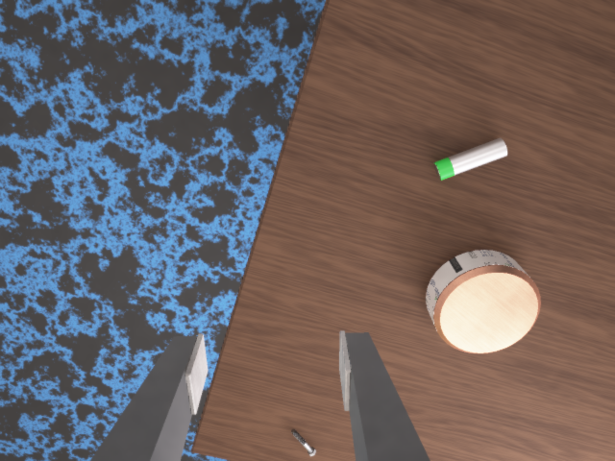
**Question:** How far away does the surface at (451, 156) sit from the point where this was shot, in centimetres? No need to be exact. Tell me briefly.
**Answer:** Depth: 33 cm.

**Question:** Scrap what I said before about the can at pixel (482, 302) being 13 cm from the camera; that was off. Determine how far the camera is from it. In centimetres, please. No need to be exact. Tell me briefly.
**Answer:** 35 cm from the camera.

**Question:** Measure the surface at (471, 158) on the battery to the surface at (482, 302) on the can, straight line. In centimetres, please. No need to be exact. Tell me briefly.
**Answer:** Approximately 11 cm.

